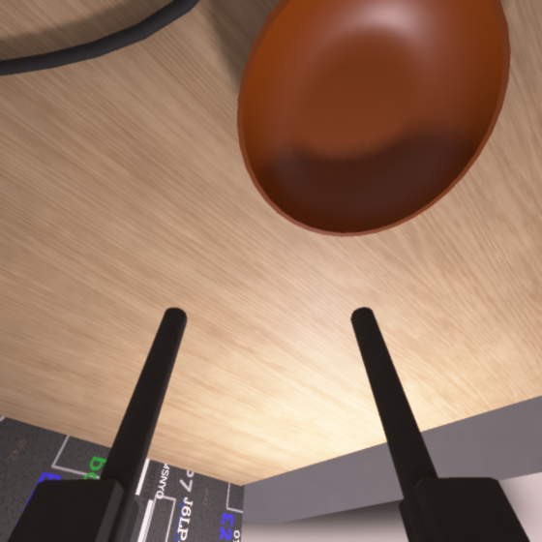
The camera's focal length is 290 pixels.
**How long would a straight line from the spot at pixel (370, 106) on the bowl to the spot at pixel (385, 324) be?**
It comes to 210 mm.

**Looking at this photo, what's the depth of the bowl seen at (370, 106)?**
It's about 170 mm away.

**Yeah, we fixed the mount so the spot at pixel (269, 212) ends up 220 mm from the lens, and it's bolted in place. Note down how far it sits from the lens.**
220 mm.

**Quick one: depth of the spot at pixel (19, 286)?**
That's 273 mm.

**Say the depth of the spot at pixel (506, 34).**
127 mm from the camera.

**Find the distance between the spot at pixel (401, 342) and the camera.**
The depth is 320 mm.

